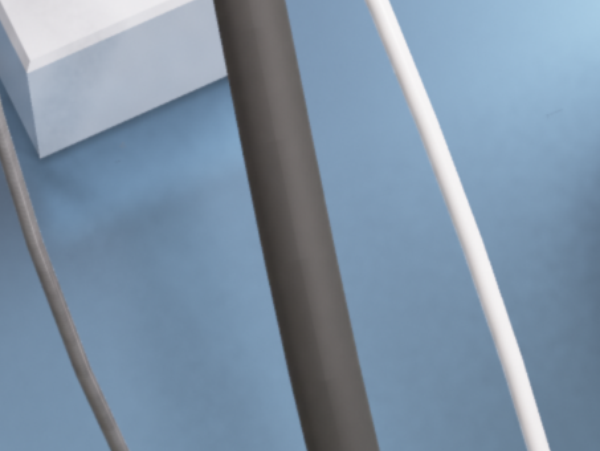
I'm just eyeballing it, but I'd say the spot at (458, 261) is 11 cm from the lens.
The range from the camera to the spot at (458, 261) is 104 cm.
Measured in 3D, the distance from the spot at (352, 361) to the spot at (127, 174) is 34 cm.
